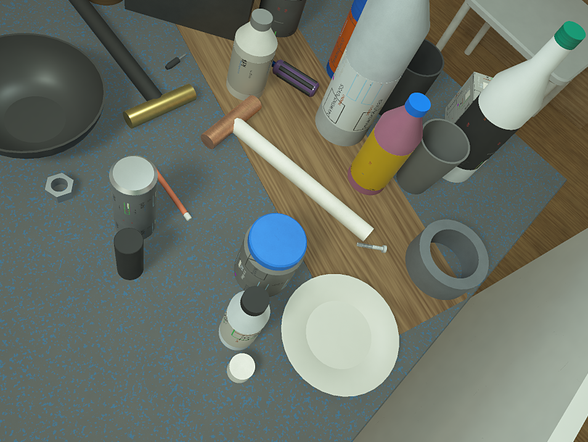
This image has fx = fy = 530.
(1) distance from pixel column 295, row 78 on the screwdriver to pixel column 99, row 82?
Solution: Approximately 304 millimetres
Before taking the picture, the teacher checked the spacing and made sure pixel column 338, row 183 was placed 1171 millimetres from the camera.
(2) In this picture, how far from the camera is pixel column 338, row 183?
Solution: 1171 millimetres
